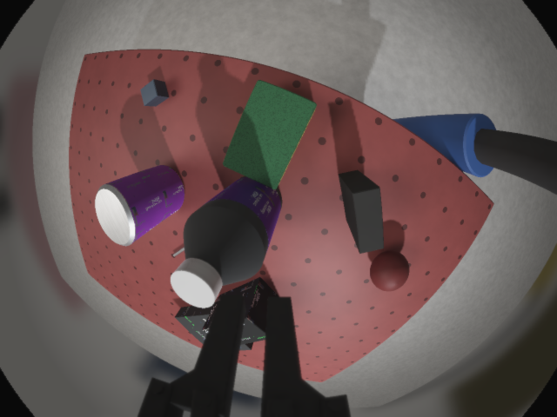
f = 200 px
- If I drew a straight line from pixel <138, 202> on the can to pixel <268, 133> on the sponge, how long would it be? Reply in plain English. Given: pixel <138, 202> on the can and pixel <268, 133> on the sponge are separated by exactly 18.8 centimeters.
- Straight line: 18.8 centimeters.
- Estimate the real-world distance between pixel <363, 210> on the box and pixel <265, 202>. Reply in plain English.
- Straight line: 10.7 centimeters.
